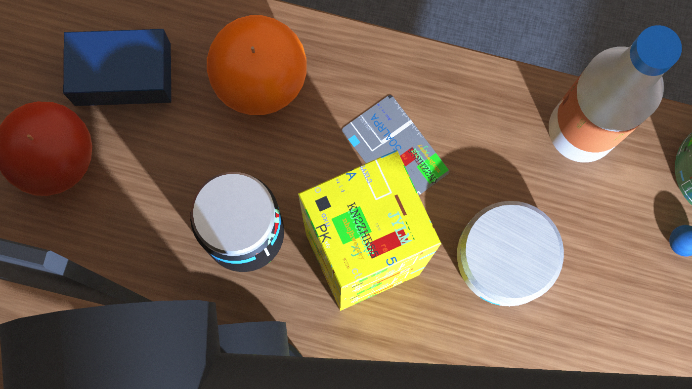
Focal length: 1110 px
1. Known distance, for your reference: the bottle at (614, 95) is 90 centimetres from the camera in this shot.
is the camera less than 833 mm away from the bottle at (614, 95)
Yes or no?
no
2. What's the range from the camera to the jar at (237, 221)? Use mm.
943
